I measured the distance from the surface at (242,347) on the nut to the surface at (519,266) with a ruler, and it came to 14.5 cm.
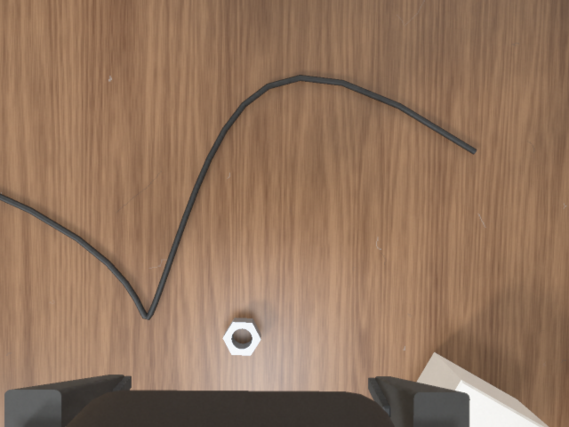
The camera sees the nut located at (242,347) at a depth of 23.4 cm.
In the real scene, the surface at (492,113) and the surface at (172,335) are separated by 19.4 cm, point to point.
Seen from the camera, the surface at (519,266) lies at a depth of 24 cm.
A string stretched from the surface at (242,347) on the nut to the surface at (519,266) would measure 14.5 cm.
